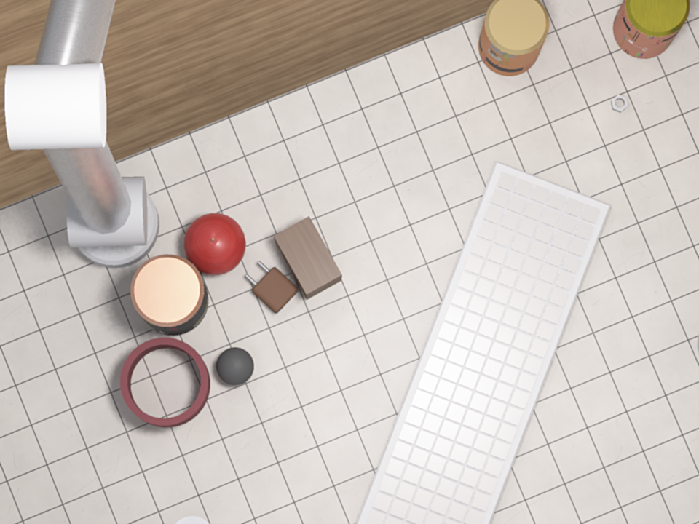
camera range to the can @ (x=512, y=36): 8.3 feet.
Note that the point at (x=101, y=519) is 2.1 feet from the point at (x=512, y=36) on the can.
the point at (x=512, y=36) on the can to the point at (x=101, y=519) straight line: 2.1 feet.
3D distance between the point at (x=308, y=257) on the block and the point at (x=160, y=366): 0.6 feet.
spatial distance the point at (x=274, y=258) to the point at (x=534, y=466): 1.1 feet.
